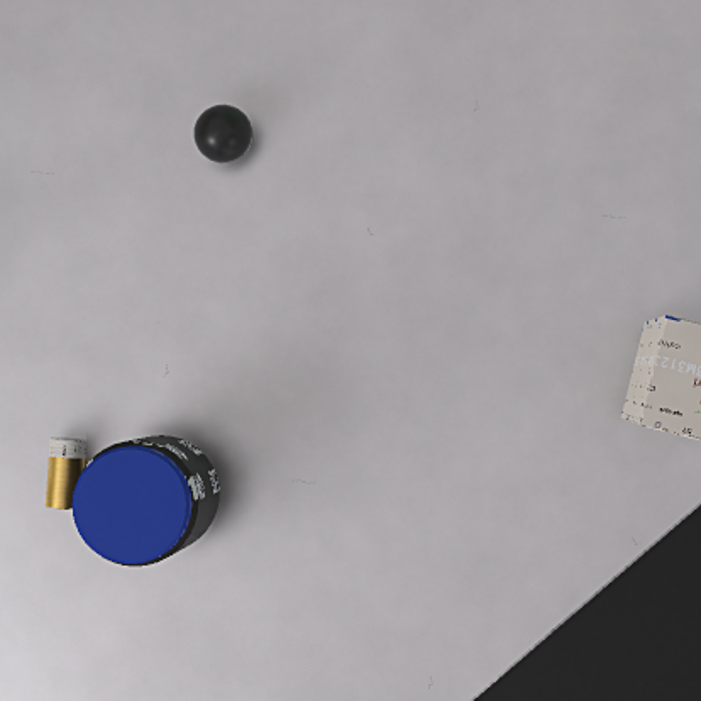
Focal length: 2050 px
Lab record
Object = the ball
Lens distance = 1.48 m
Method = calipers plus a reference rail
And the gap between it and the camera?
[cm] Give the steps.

Distance ≈ 148.0 cm (given)
So the depth is 148.0 cm.
